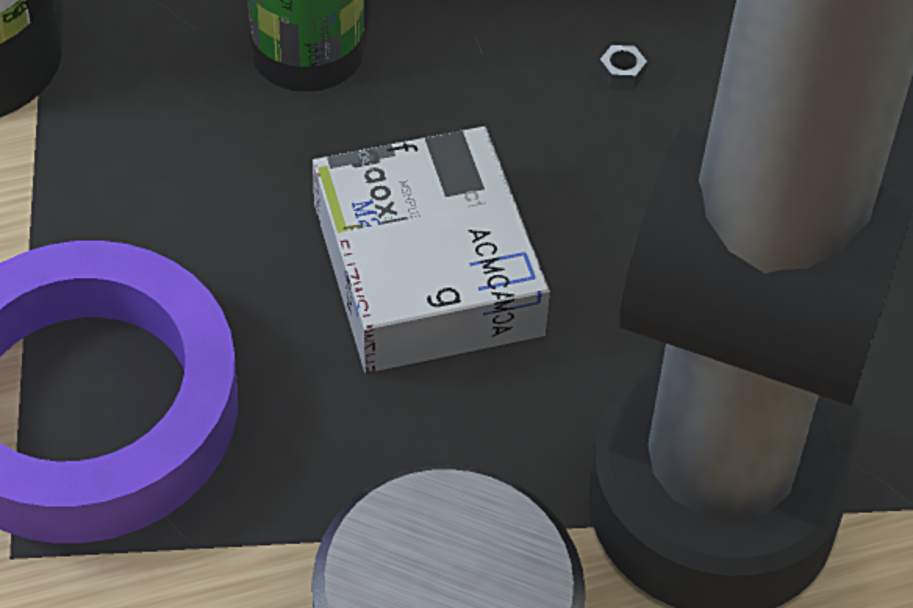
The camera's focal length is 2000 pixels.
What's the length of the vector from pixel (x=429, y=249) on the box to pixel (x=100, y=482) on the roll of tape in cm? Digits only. 14.4
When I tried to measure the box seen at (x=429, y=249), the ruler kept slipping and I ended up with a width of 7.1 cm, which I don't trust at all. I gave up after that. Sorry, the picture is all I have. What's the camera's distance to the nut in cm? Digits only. 80.9
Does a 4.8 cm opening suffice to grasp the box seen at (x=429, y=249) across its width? no
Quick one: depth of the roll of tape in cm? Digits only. 66
